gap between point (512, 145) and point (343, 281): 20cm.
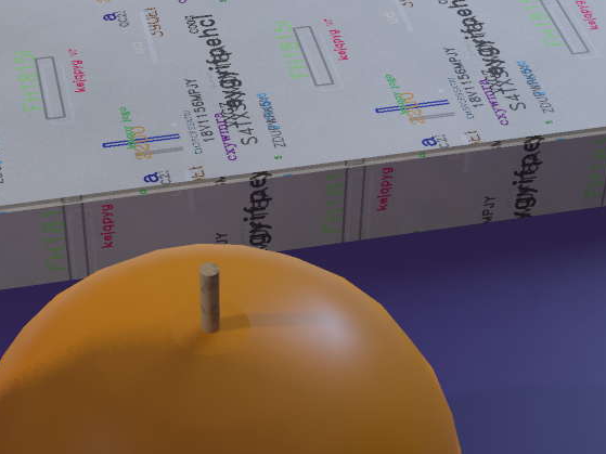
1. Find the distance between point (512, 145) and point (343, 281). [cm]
20
